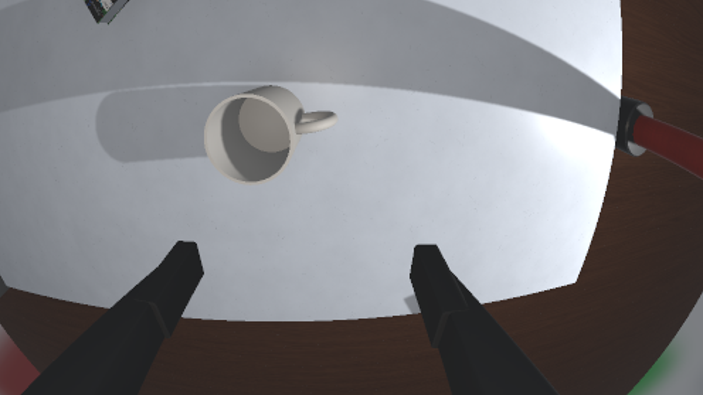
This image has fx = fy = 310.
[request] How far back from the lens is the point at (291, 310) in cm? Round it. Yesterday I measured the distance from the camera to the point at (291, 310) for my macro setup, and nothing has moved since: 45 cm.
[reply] 45 cm
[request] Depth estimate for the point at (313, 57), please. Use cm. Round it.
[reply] 30 cm
